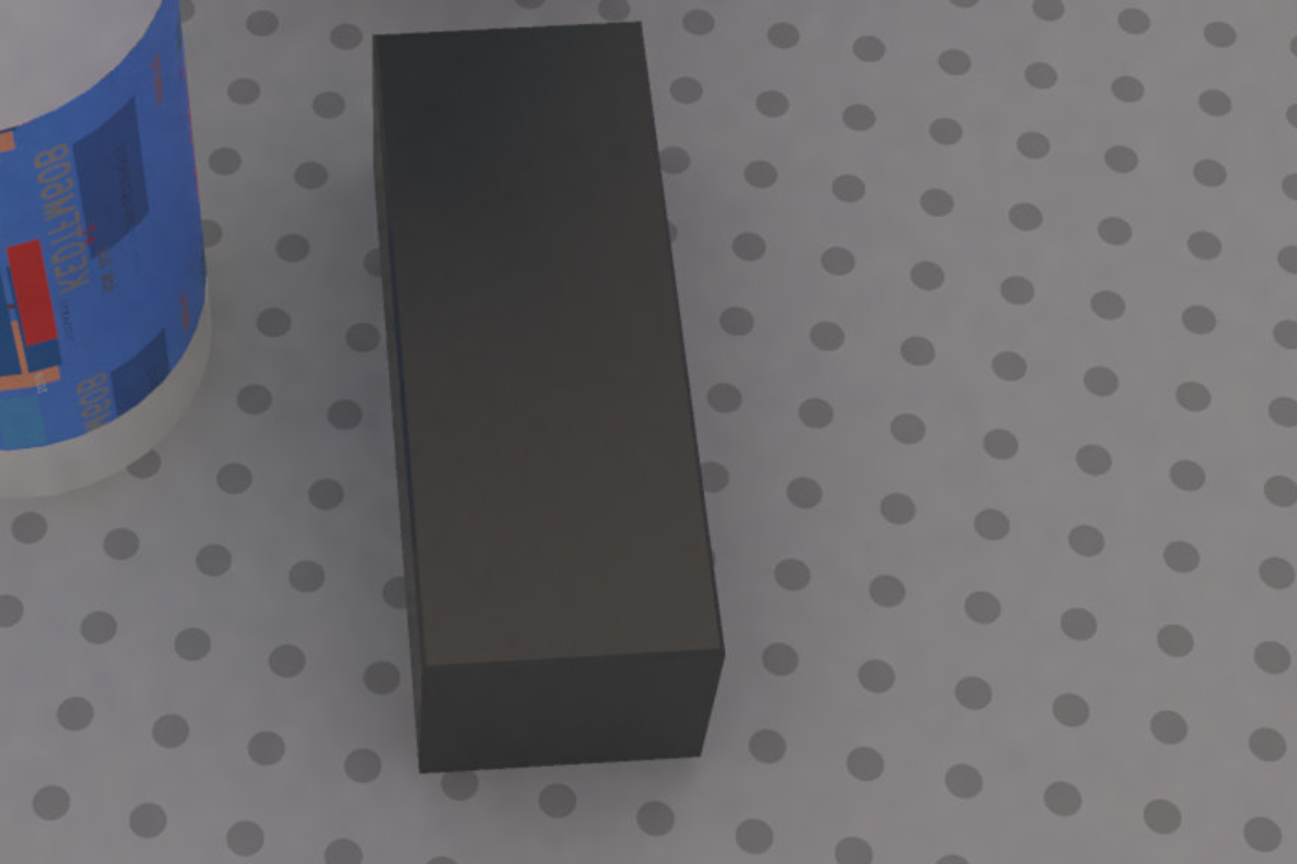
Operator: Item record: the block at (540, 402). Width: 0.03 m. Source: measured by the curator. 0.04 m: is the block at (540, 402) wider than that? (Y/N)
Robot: N.
